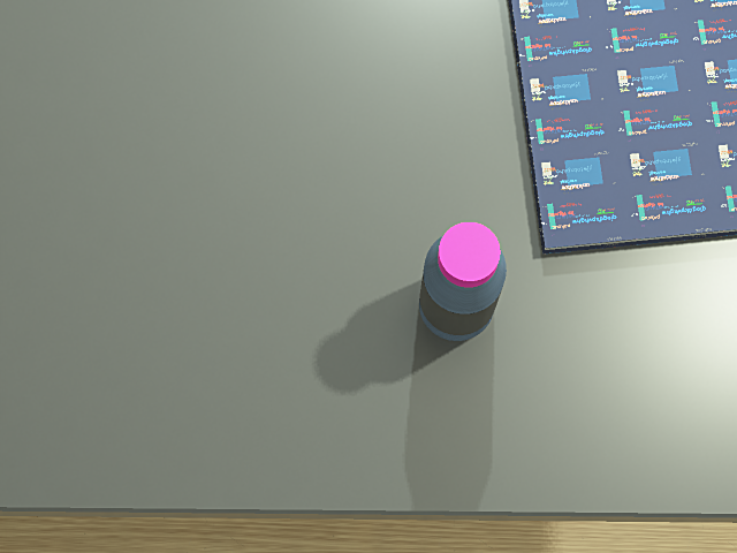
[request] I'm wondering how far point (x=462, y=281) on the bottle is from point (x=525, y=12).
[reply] approx. 21.2 centimeters
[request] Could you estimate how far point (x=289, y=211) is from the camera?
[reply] approx. 90.5 centimeters
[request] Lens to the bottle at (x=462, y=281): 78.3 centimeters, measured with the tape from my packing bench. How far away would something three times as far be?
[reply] 234.9 centimeters
